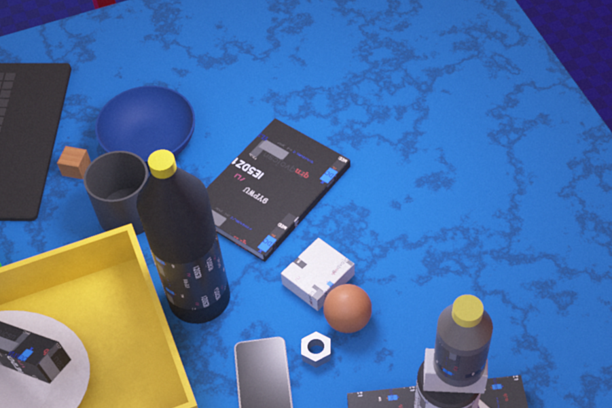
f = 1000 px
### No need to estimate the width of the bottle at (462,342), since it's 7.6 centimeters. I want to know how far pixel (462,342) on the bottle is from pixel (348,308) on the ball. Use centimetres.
50.6

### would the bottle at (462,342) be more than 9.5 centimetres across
no

